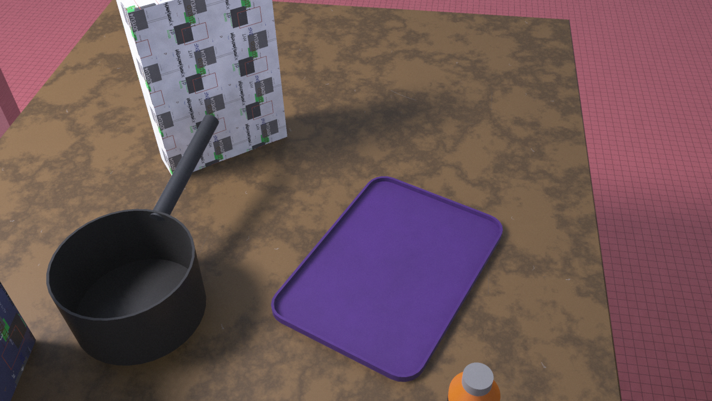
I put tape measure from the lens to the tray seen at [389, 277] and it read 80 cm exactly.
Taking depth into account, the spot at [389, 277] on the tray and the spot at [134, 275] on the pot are 30.2 cm apart.
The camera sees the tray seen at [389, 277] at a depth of 80 cm.
